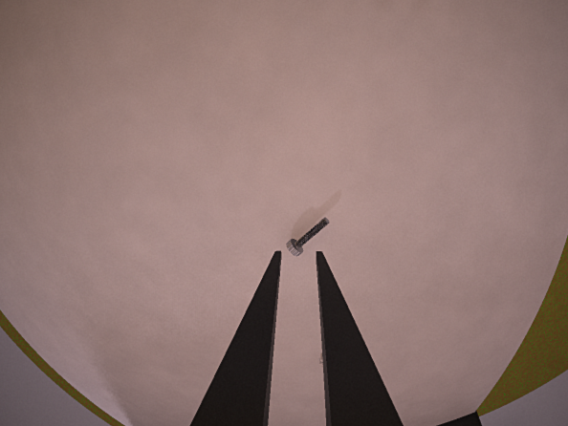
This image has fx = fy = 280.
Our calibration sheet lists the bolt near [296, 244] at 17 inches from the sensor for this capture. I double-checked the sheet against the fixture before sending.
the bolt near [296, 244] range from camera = 17 inches.
